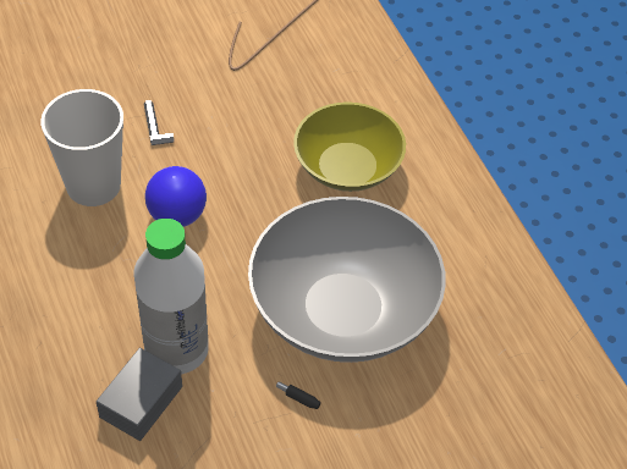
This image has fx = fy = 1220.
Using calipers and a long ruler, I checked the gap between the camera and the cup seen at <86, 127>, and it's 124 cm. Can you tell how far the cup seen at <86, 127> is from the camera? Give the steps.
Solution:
Distance ~ 124.0 cm (from the question)
No estimate is needed, so the answer is 124.0 cm.
